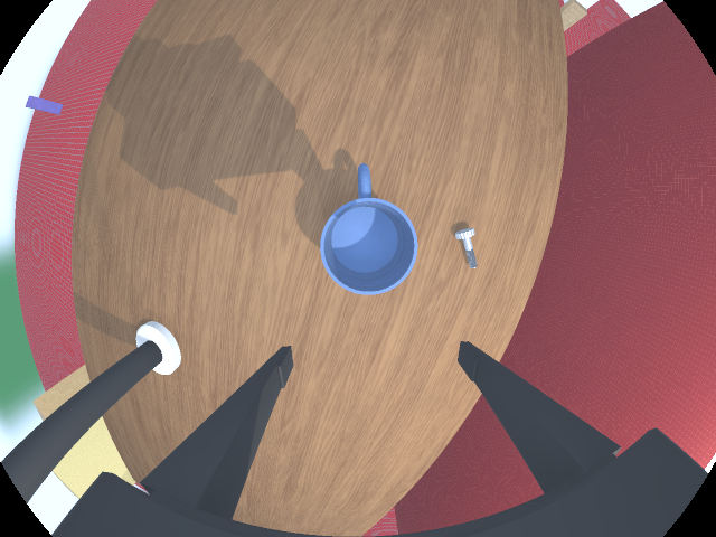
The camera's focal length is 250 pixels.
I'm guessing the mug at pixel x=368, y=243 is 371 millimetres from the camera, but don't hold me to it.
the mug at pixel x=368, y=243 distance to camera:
287 millimetres
